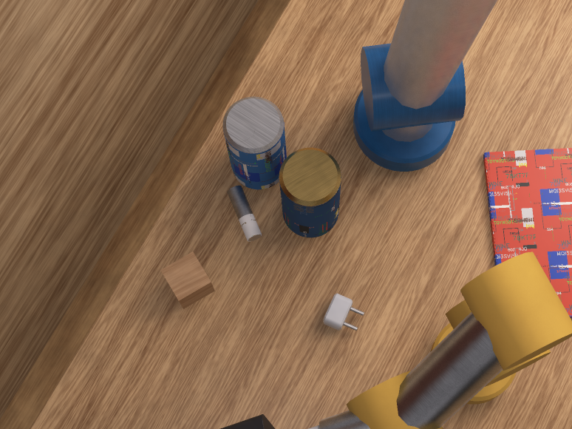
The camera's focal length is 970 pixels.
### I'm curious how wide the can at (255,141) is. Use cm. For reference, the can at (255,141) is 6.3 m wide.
I think there's been a mix-up: it looks like 6.3 cm, not 6.3 m.

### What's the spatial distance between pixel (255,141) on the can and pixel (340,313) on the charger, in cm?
21.4 cm.

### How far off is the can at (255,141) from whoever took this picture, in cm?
103.3 cm.

